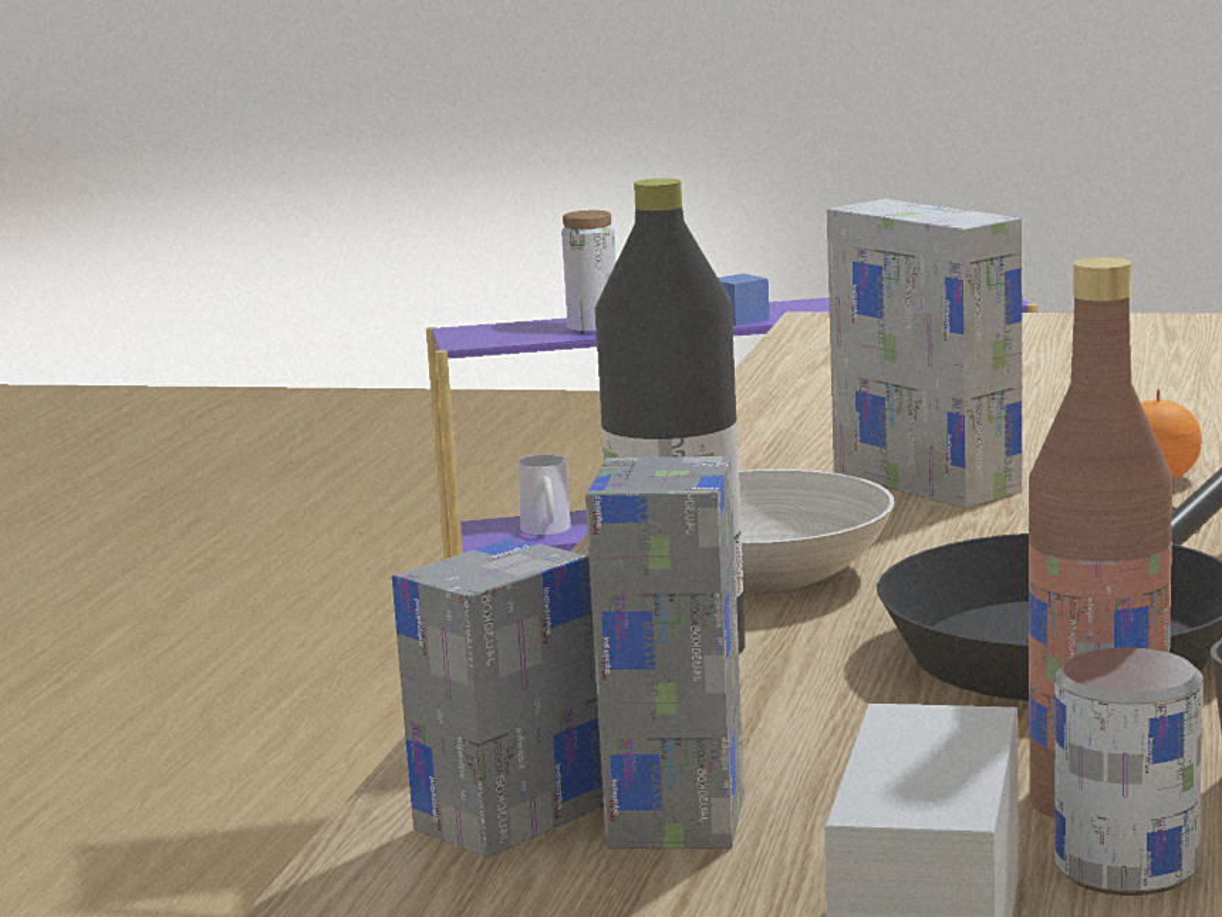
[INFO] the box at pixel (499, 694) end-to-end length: 0.16 m.
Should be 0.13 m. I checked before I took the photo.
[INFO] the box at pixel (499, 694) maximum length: 0.13 m.
